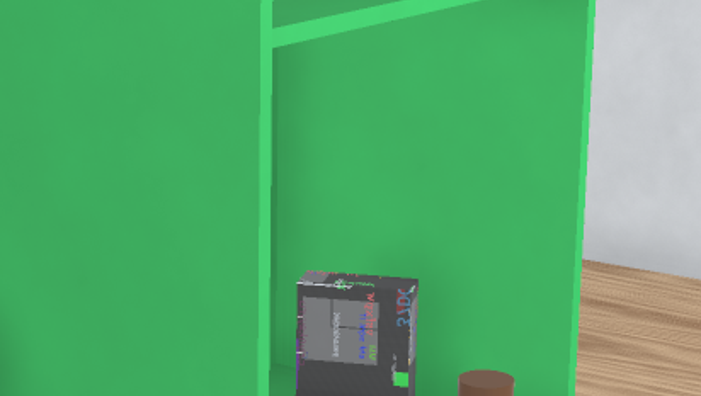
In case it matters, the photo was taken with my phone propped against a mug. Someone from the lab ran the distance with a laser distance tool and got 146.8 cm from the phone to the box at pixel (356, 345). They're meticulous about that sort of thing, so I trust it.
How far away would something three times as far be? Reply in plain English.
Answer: Going by the figure you gave, it's 440.4 cm.
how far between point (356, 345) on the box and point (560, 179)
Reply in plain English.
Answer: The straight-line distance between point (356, 345) on the box and point (560, 179) is 18.7 cm.
